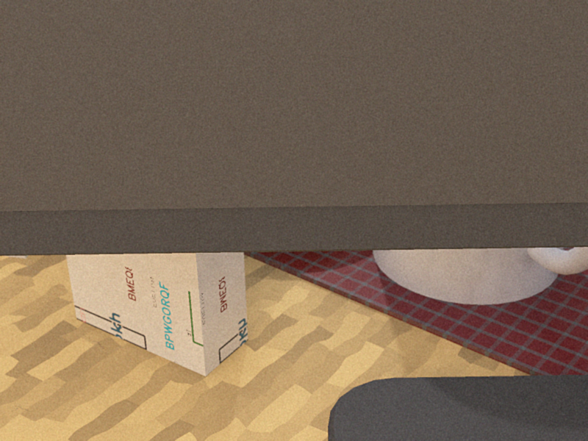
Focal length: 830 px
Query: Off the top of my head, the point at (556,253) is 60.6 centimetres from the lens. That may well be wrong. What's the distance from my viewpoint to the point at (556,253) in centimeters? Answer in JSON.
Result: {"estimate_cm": 34.5}
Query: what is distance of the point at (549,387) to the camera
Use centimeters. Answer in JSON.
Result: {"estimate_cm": 30.5}
